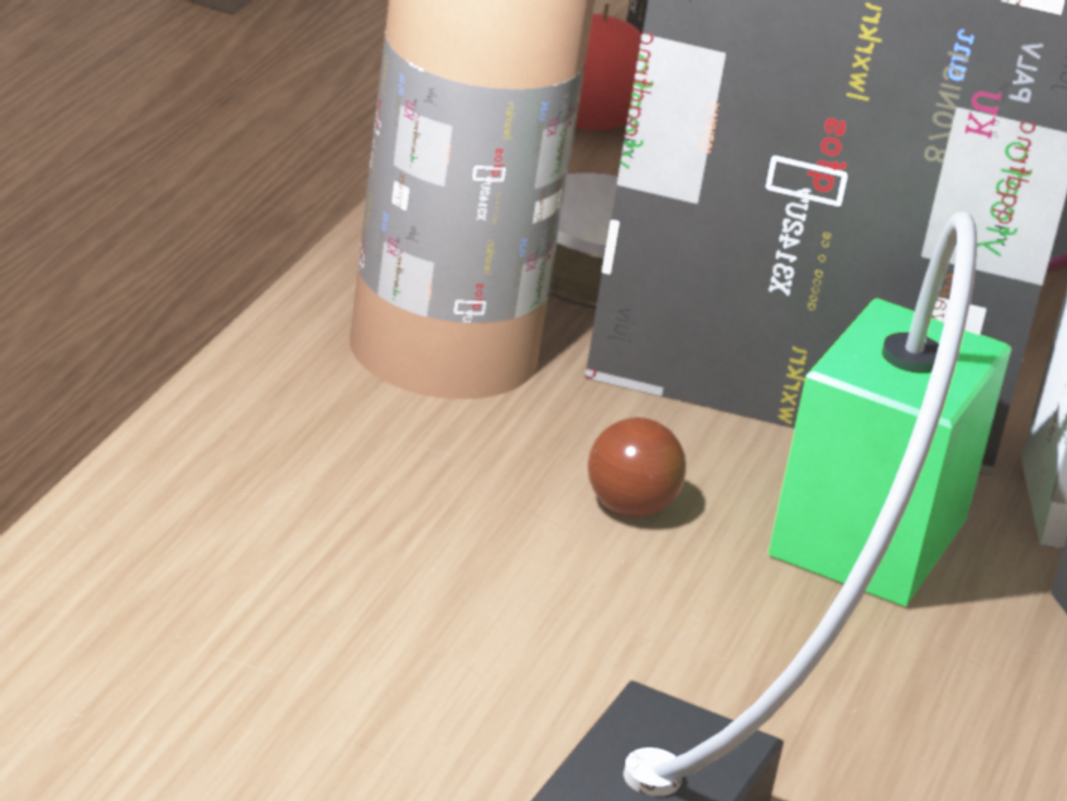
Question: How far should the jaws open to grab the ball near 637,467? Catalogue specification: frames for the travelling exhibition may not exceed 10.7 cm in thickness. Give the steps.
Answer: Distance from the camera ~ 119.4 cm
Endpoints: (588, 467), (685, 467)
Size in the image = 685 - 588 = 97 px
Focal length ~ 2800 px
Real size = distance from the camera * size in the image / focal length = 119.4 * 97 / 2800 = 4.1 cm
